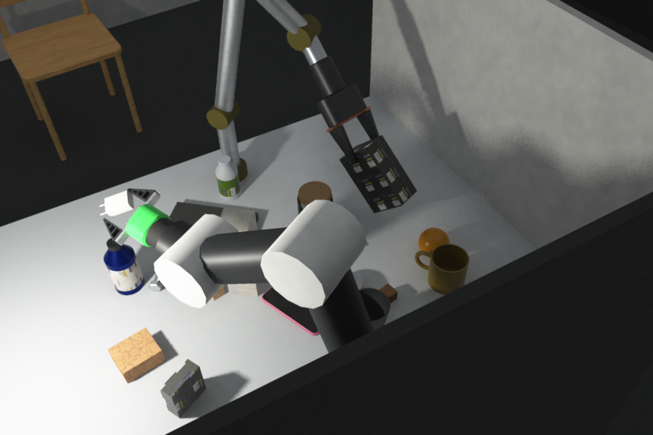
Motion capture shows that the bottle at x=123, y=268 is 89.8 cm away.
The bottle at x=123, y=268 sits 89.8 cm from the camera.
